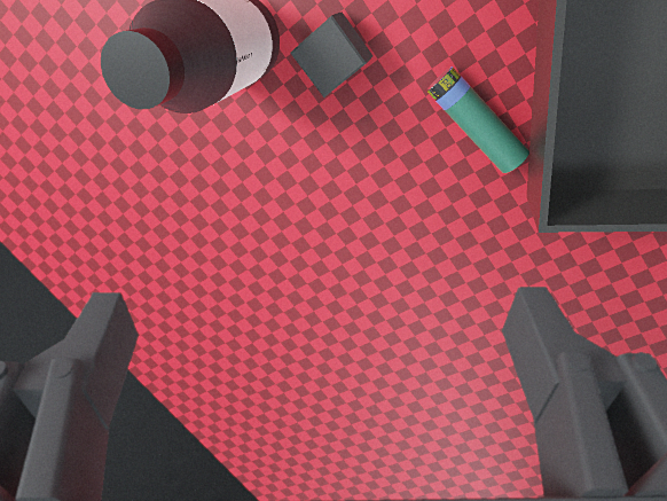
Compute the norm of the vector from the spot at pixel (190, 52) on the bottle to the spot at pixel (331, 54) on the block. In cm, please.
approx. 8.1 cm
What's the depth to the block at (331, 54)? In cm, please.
approx. 25.9 cm
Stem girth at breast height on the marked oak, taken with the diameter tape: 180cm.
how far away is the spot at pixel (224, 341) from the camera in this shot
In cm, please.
approx. 41.3 cm
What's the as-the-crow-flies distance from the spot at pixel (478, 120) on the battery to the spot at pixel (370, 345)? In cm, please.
approx. 18.8 cm
